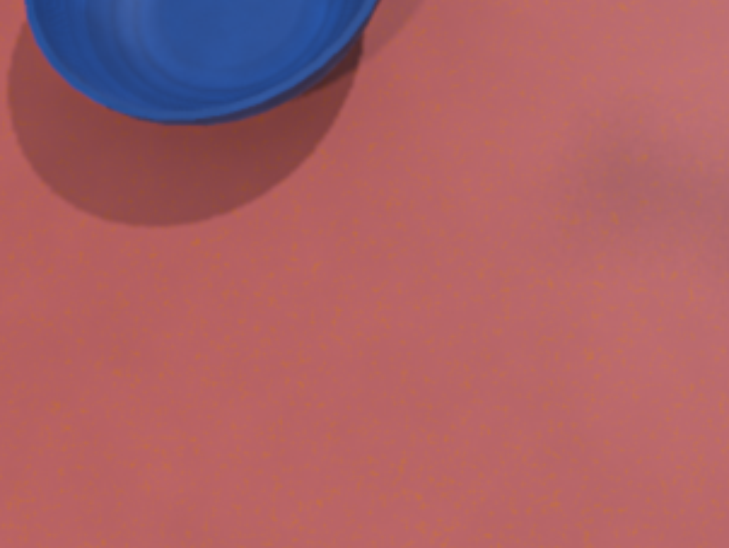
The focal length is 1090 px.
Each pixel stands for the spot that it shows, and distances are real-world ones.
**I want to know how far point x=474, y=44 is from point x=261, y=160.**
~8.3 cm

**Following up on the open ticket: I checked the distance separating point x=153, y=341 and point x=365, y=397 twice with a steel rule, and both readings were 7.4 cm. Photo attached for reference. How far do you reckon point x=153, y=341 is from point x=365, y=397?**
It comes to 7.4 cm.

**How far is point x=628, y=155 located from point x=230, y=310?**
It comes to 13.7 cm.

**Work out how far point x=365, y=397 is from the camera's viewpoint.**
The depth is 34.1 cm.

